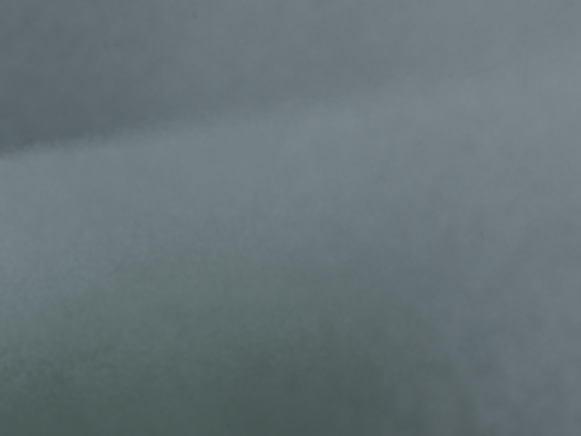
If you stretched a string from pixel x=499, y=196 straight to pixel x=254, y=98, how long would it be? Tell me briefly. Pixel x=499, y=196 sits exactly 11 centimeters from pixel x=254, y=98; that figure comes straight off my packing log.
11 centimeters

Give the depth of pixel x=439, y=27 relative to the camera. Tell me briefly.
Depth: 28.5 centimeters.

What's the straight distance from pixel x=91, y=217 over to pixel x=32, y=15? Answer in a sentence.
It comes to 7.1 centimeters.

